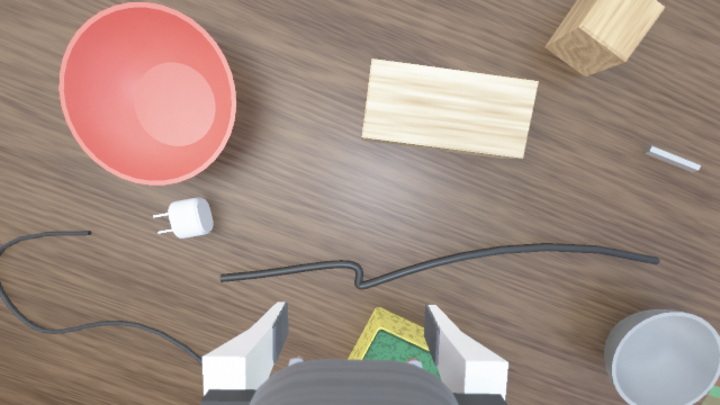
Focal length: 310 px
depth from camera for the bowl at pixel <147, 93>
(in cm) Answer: 23.1
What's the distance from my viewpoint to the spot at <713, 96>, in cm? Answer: 23.5
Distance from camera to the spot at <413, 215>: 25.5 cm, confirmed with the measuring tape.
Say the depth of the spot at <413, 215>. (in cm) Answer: 25.5
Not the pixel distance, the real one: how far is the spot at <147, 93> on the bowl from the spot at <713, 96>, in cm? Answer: 44.2
